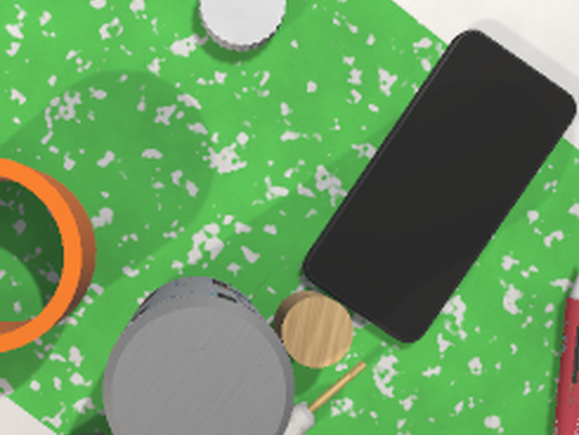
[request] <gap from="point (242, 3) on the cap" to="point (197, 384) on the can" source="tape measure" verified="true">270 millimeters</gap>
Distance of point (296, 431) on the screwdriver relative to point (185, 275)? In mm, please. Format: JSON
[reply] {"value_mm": 136}
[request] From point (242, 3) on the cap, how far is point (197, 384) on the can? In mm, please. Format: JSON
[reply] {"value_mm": 270}
